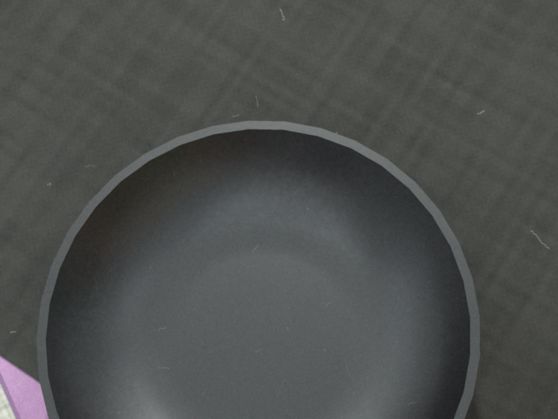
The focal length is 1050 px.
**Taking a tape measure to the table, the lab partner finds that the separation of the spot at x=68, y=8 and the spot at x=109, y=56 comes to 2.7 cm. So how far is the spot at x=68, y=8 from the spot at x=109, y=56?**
2.7 cm

